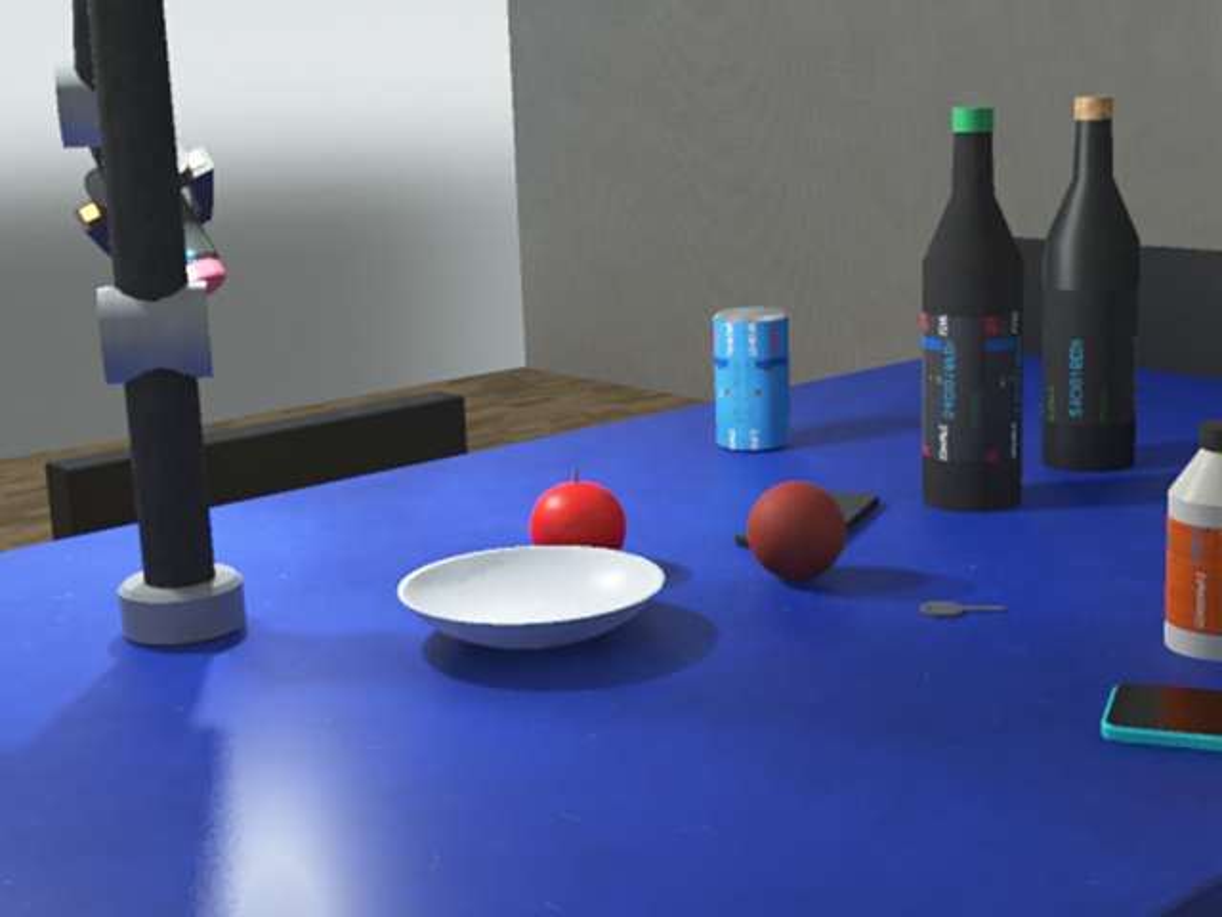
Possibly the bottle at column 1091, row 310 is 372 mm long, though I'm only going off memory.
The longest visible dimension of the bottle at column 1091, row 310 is 302 mm.
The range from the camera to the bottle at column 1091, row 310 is 1465 mm.
